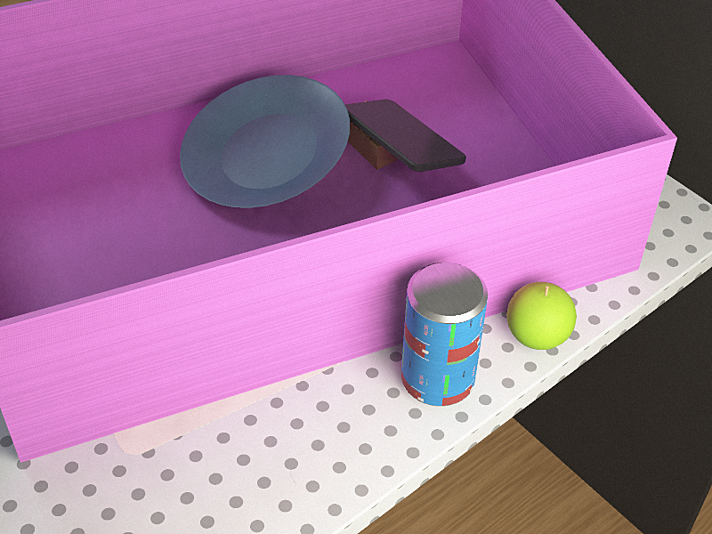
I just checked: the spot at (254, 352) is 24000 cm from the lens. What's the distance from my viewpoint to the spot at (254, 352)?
It looks closer to 97.3 cm, so I'd double-check that 24000 cm.
